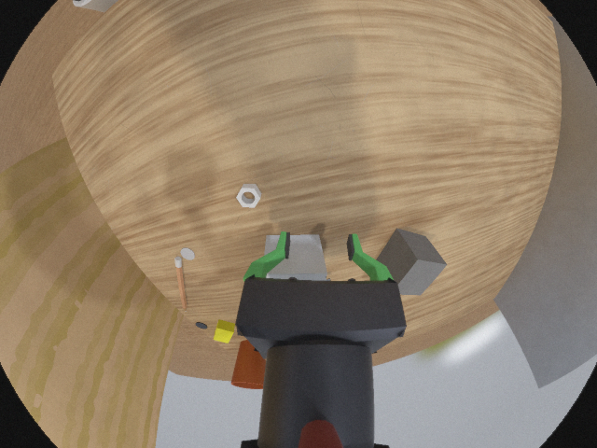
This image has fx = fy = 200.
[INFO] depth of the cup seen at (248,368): 0.303 m
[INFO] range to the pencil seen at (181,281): 0.242 m
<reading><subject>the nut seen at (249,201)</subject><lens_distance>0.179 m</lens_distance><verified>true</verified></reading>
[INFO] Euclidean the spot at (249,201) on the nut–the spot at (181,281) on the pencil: 0.156 m
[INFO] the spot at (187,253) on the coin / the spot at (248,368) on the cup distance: 0.237 m
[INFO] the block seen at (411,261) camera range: 0.176 m
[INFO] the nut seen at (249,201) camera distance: 0.179 m
